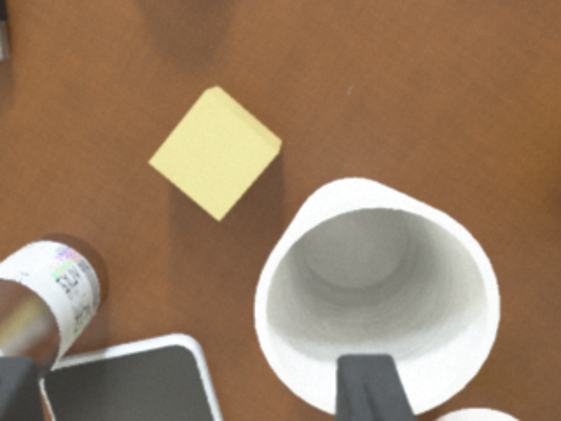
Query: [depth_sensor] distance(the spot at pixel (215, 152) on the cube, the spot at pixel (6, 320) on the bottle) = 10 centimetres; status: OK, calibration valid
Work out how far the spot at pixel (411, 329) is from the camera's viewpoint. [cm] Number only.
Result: 25.2
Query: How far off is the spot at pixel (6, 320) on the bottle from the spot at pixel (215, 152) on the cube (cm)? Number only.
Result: 10
